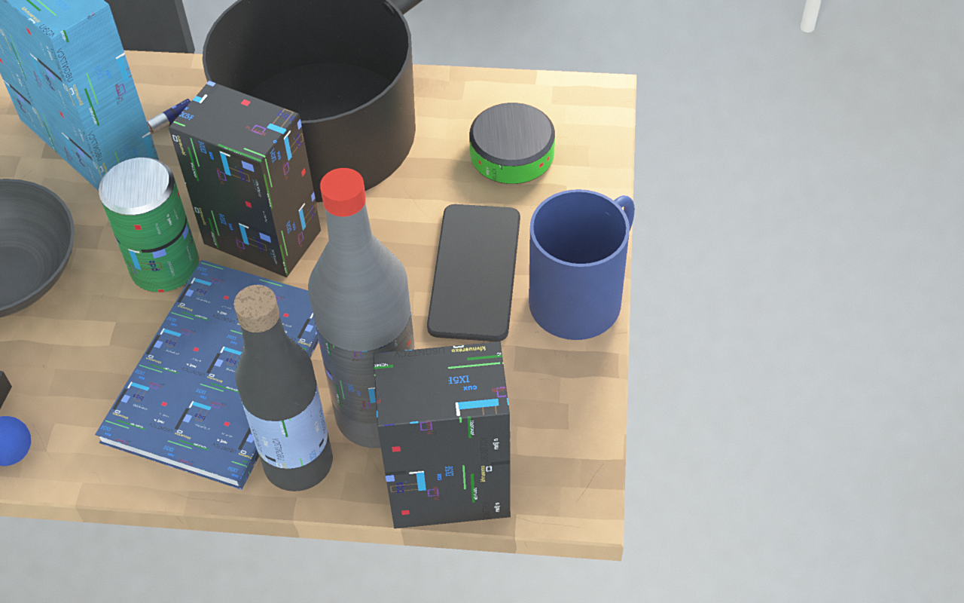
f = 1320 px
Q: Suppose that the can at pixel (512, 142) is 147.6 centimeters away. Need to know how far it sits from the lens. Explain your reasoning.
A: Depth ≈ 147.6 cm (given)
There's nothing to calculate: the depth is 147.6 cm.
